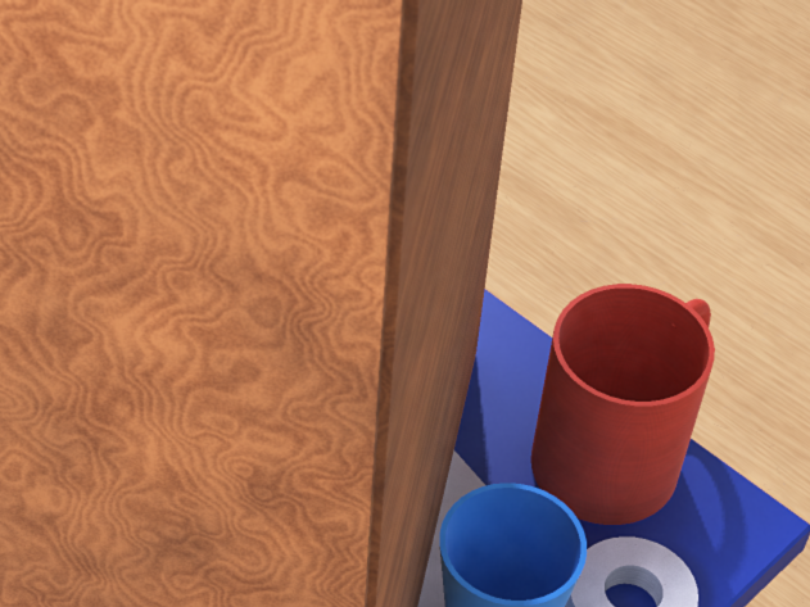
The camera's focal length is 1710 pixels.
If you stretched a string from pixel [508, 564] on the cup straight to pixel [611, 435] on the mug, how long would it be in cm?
8.9 cm
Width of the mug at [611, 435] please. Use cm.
8.4 cm
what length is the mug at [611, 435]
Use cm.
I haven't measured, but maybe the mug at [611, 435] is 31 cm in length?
13.9 cm
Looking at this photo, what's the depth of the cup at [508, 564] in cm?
93.2 cm
